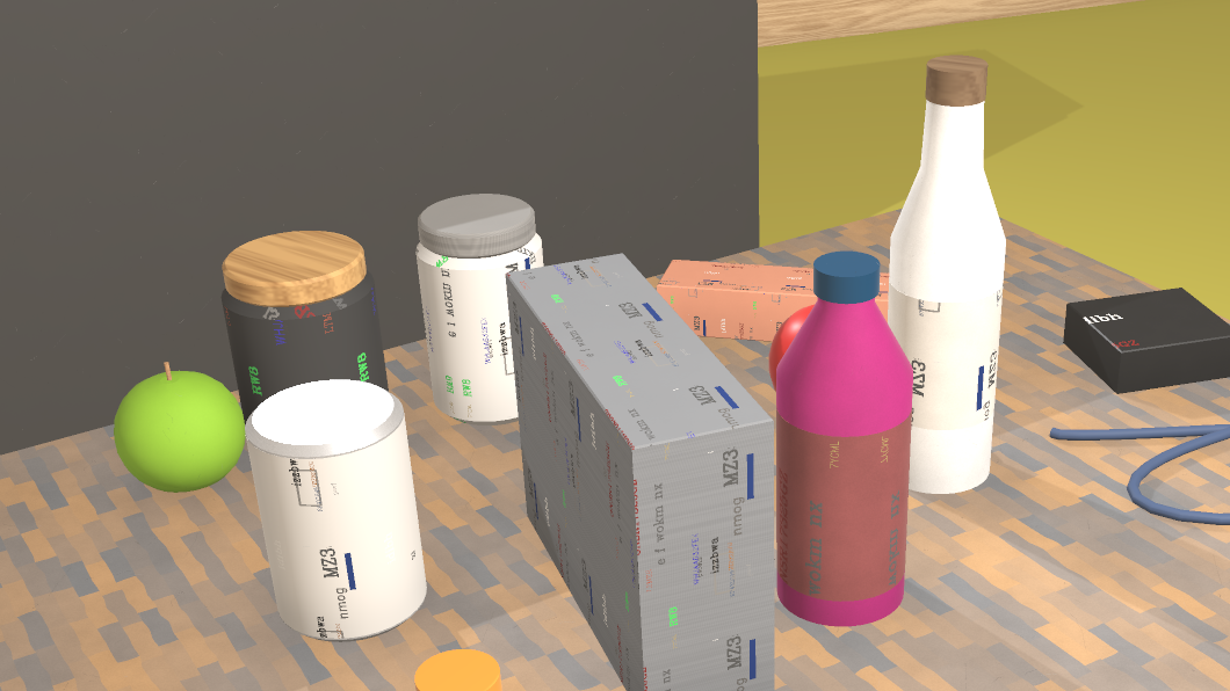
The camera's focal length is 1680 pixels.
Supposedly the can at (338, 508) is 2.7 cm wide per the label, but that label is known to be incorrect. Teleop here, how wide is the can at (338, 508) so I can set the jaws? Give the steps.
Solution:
Depth ≈ 79.9 cm
Opposite edges: (262, 523), (414, 497)
Apparent size = sqrt((414 - 262)^2 + (523 - 497)^2) = 154 px
True size = depth * apparent size / focal length = 79.9 * 154 / 1680 = 7.3 cm
